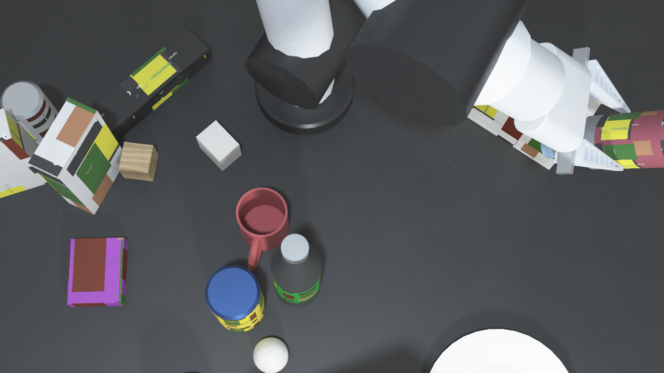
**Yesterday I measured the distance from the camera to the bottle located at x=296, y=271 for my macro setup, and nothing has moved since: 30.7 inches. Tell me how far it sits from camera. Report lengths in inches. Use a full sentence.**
The distance from the camera to the bottle located at x=296, y=271 is 30.7 inches.

